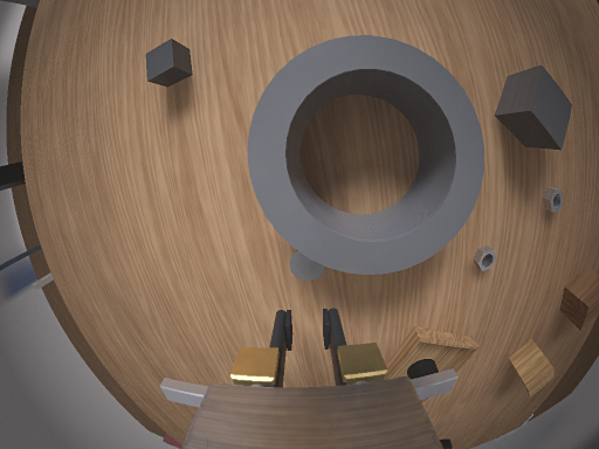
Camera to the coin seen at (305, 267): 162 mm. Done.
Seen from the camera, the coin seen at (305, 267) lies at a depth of 162 mm.
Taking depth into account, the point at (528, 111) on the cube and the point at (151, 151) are 259 mm apart.
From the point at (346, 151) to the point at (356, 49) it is 66 mm.
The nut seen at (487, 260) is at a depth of 141 mm.
